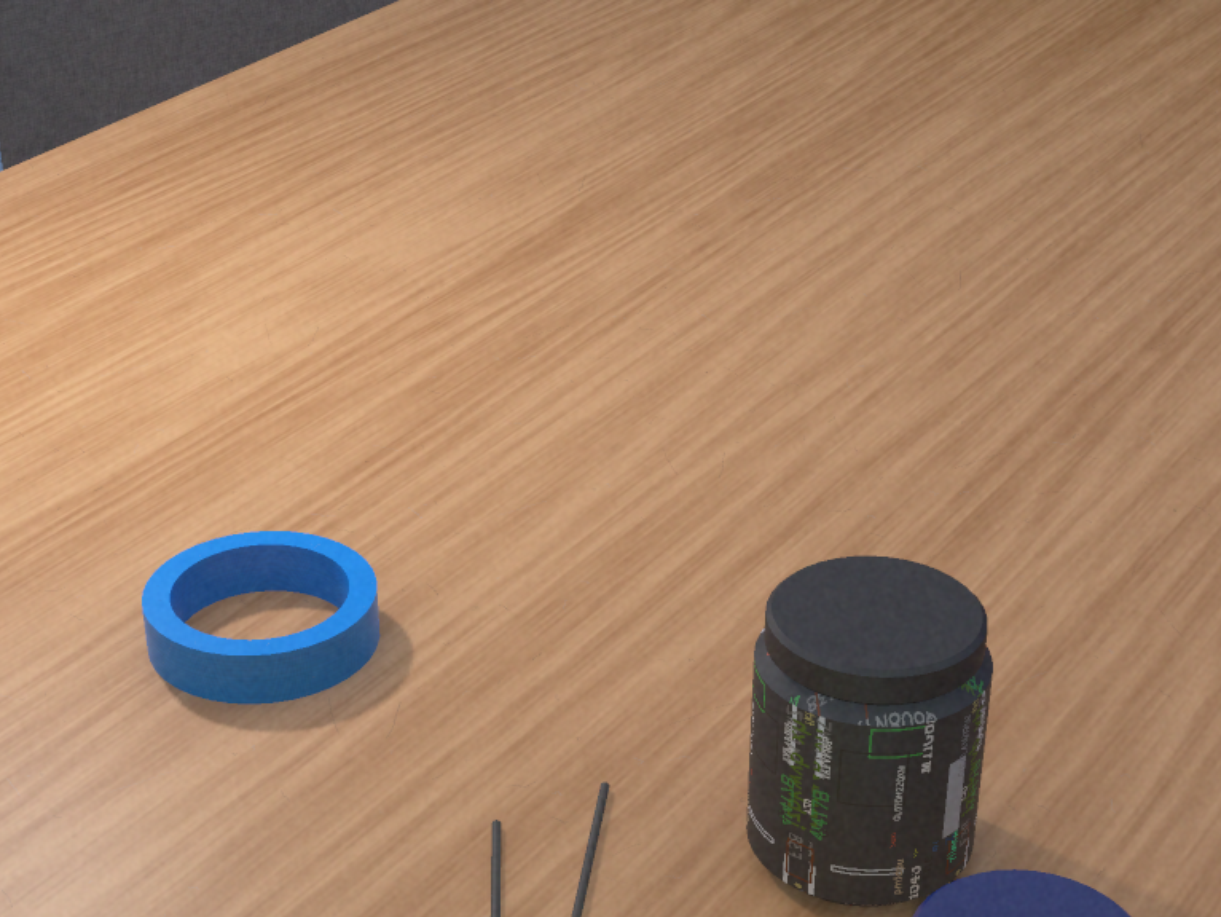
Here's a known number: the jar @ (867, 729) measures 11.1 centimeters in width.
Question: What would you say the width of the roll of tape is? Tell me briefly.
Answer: 13 centimeters wide.

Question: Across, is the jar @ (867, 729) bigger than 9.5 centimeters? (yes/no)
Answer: yes

